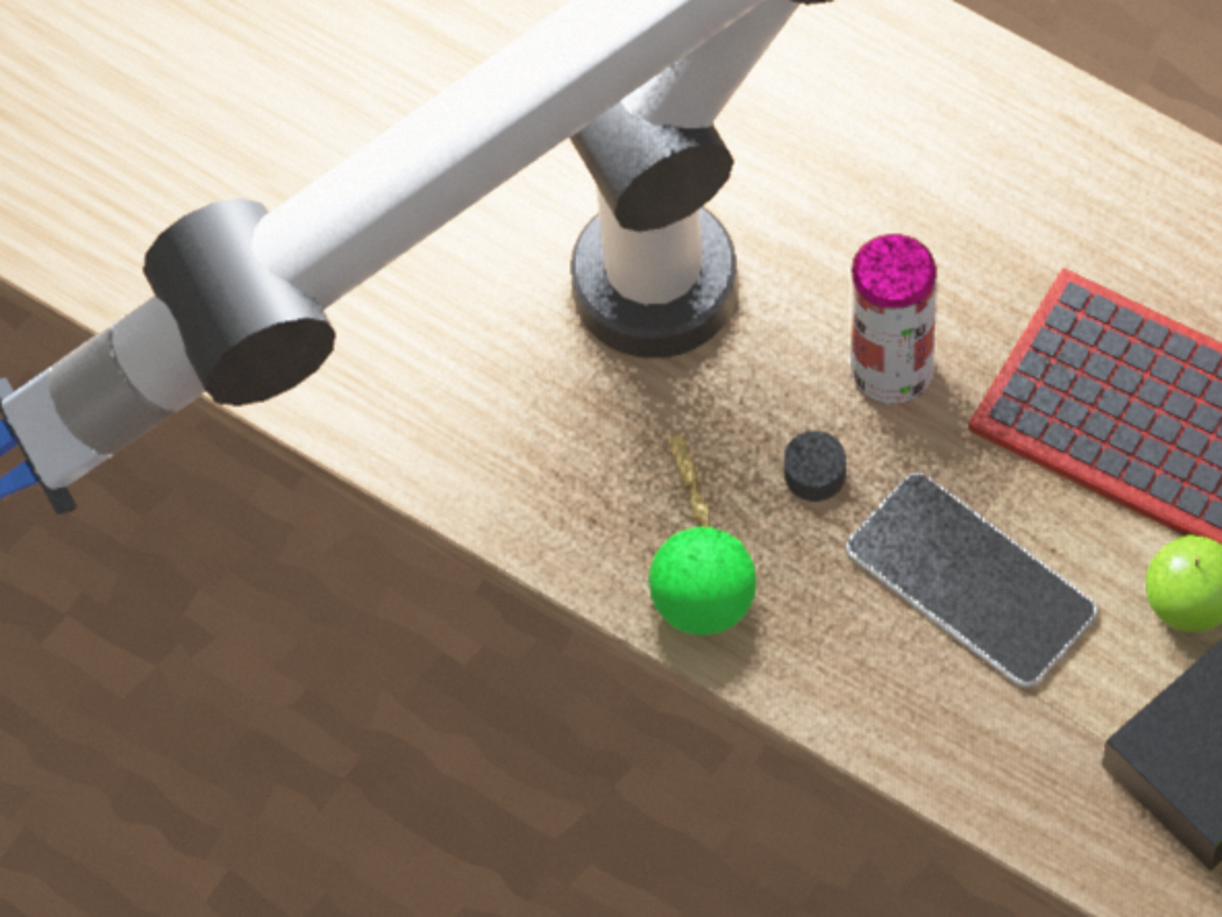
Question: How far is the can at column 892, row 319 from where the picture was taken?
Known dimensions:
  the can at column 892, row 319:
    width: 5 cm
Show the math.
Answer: Real size = 5.0 cm (as stated)
Endpoints: (851, 319), (934, 319)
Apparent size = 934 - 851 = 83 px
Focal length ≈ 4170 px
Depth = focal length * real size / apparent size = 4170 * 5.0 / 83 = 251.2 cm
